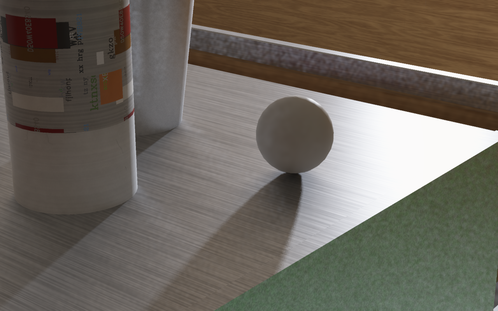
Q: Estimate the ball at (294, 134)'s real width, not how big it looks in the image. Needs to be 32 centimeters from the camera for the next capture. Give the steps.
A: Depth ~ 47.8 cm
Opposite edges: (256, 134), (333, 134)
Apparent size = 333 - 256 = 77 px
Focal length ~ 950 px
Real size = depth * apparent size / focal length = 47.8 * 77 / 950 = 3.9 cm
